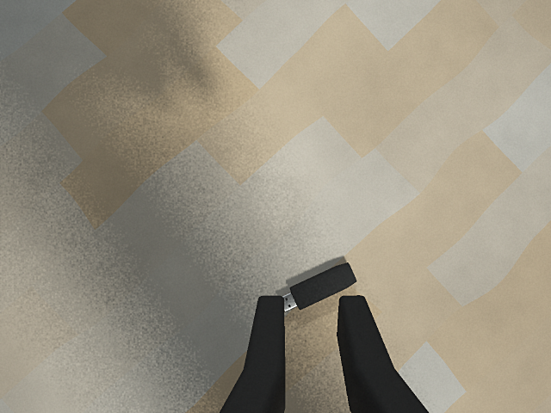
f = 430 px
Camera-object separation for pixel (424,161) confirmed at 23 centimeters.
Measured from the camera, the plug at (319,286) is 22 centimeters away.
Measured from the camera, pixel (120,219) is 22 centimeters away.
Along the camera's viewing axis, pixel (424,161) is 23 centimeters out.
